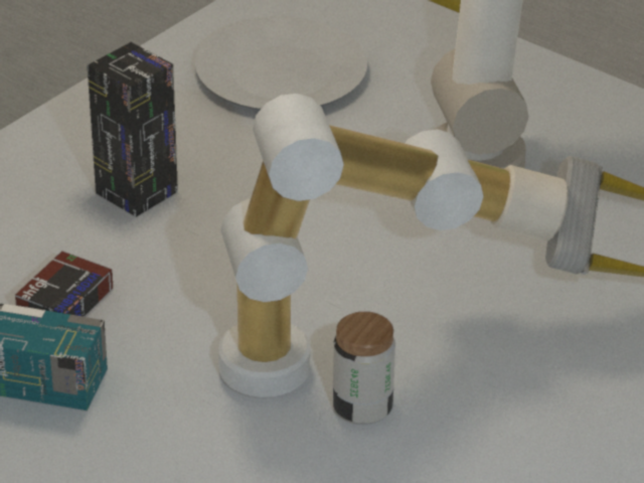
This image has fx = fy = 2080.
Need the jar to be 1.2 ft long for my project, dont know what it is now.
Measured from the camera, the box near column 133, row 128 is 7.8 ft away.
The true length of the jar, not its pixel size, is 0.4 ft.
